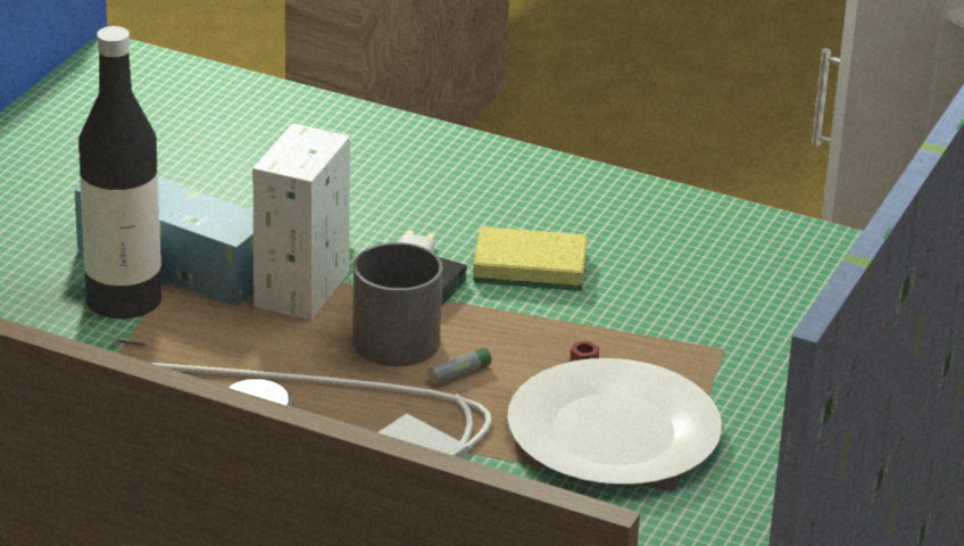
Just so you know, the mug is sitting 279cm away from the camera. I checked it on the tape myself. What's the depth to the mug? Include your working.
Depth: about 279.0 cm, as given
Answer: 279.0 cm
